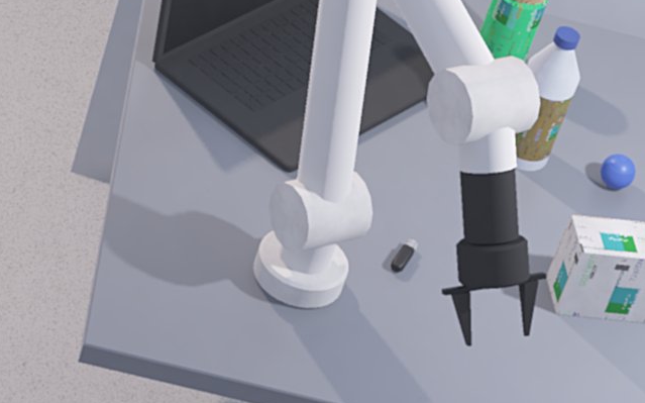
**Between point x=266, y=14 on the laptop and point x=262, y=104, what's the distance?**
My estimate is 0.18 m.

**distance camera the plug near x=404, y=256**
I'd say 3.93 m.

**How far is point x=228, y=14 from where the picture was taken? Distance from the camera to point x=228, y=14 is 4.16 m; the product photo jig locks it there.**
It's 4.16 m away.

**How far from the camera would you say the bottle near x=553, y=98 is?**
That's 4.06 m.

